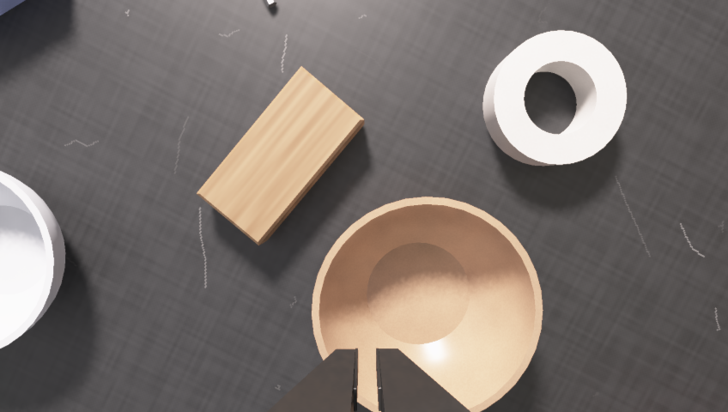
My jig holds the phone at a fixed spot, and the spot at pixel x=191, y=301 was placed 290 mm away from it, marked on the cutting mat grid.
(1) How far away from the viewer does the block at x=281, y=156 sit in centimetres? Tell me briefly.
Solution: That's 26 cm.
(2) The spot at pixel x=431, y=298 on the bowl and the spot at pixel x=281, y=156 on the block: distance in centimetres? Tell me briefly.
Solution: 12.6 cm
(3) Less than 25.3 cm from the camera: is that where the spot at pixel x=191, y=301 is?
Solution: no
